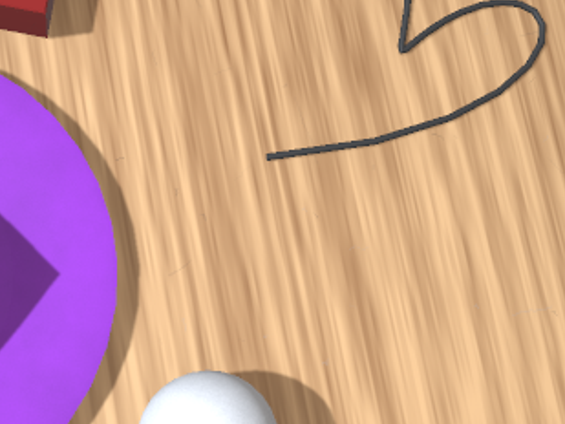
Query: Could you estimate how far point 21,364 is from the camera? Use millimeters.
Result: 421 mm
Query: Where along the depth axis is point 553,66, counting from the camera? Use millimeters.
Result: 539 mm
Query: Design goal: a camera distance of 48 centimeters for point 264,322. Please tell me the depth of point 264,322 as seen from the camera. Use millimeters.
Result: 463 mm
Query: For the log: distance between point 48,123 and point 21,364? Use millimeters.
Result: 122 mm
